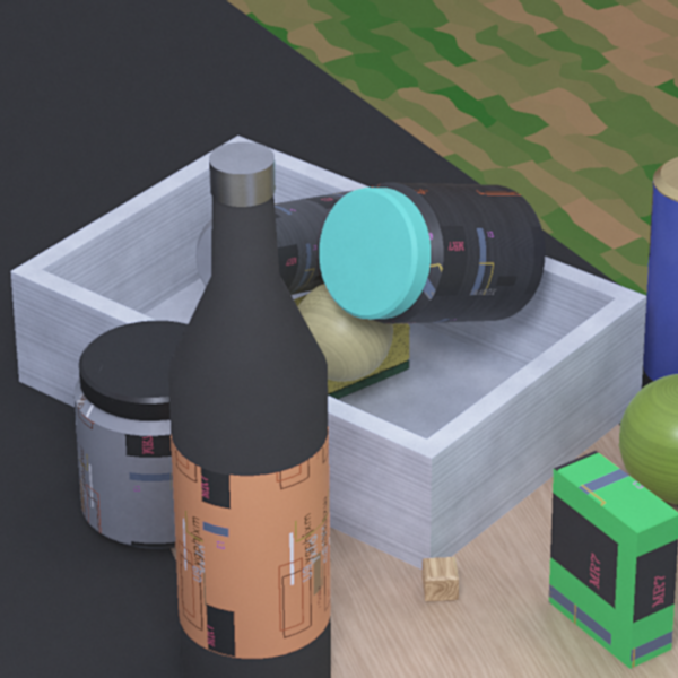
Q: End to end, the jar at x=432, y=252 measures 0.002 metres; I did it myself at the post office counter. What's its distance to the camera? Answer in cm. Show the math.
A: 0.002 metres can't be right, so I'll go by the picture.
Physical span ≈ 12.9 cm
Edges: (320, 253), (545, 253)
Span in pixels = 545 - 320 = 225 px
Focal length ≈ 3070 px
Distance from the camera = focal length × physical span / span in pixels = 3070 × 12.9 / 225 = 176.0 cm
